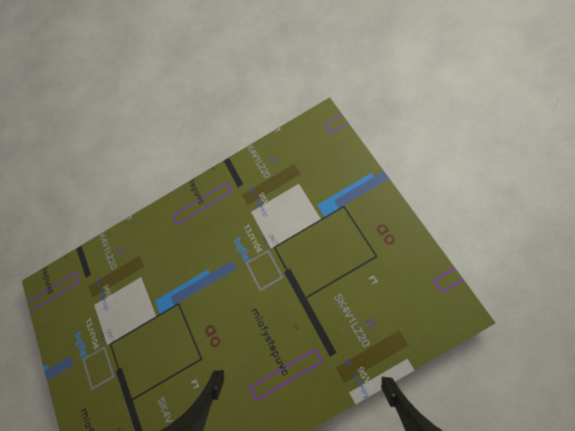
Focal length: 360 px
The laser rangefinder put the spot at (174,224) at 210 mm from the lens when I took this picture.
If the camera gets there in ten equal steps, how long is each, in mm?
21 mm

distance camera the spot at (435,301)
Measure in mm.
172 mm

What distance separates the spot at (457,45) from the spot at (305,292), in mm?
177 mm

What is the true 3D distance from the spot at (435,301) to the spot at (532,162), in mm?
95 mm

